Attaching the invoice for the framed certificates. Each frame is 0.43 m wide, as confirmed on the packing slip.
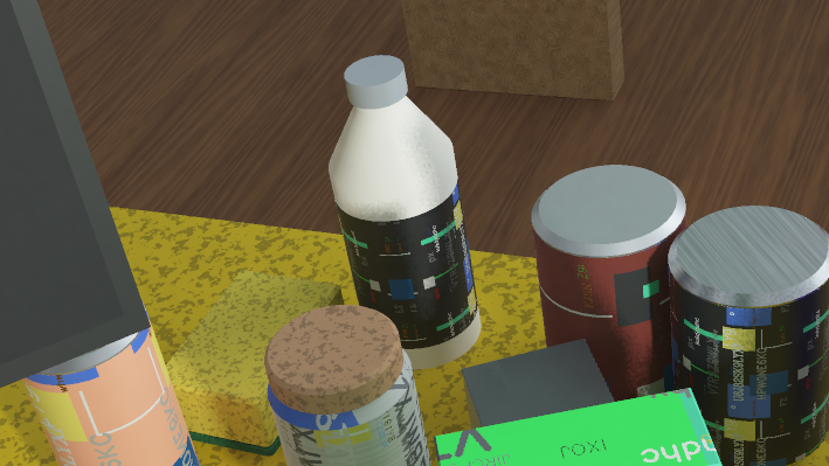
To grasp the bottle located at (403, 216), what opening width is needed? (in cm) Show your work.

Depth ≈ 74.3 cm
Edge pixels: (340, 221), (460, 202)
Size in pixels = √((460 − 340)² + (221 − 202)²) = 121 px
Focal length ≈ 1430 px
Actual size = depth × size in pixels / focal length = 74.3 × 121 / 1430 = 6.3 cm
